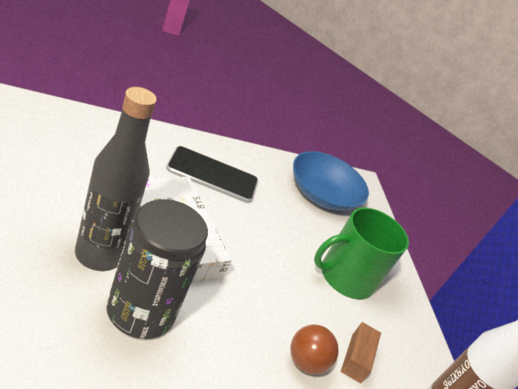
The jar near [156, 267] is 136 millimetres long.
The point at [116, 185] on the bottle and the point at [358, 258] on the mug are 292 millimetres apart.
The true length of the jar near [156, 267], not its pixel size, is 136 millimetres.
